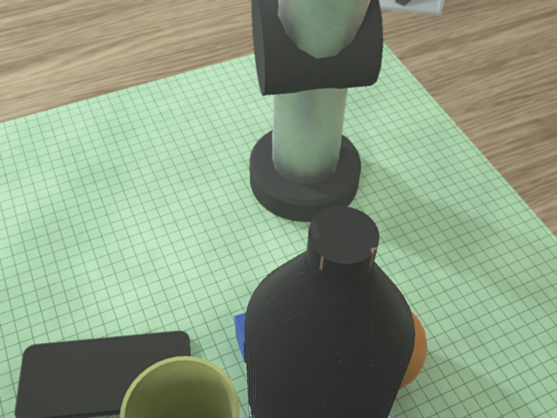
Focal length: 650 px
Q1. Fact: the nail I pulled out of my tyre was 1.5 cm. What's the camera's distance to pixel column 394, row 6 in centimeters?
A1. 213.9

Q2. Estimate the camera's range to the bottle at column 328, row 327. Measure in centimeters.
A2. 29

